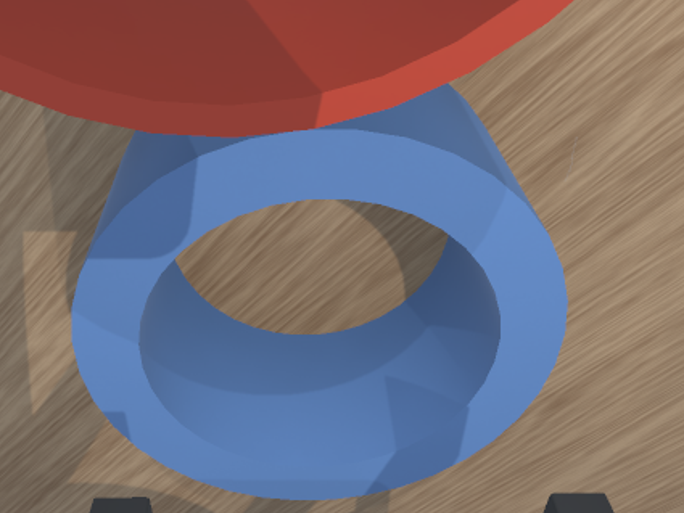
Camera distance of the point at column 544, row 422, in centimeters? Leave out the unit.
23.9
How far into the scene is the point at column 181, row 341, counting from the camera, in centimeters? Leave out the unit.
17.2
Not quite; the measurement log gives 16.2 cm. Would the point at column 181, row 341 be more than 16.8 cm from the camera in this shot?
No
